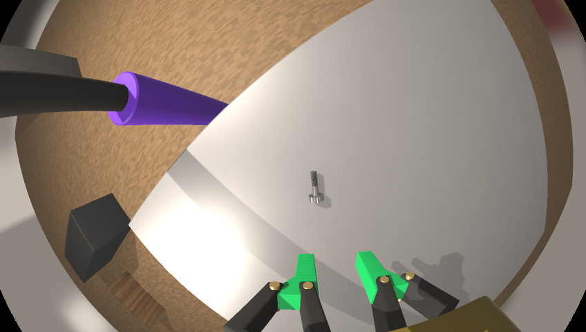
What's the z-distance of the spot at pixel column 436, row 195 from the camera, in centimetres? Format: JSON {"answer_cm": 26}
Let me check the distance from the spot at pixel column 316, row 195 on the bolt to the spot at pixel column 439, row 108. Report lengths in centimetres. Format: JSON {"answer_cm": 23.2}
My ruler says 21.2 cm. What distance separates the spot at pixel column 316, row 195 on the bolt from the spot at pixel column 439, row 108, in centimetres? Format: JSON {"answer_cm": 21.2}
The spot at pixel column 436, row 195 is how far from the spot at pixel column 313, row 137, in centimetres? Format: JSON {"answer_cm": 20.4}
